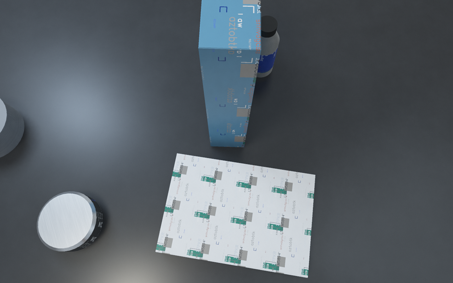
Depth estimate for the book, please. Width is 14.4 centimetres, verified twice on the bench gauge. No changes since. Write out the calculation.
True span = 14.4 cm (your figure)
Edge pixels: (231, 264), (248, 164)
Span in the image = √((248 − 231)² + (264 − 164)²) = 101 px
Focal length ≈ 330 px
Depth = focal length × true span / span in the image = 330 × 14.4 / 101 = 47.0 cm
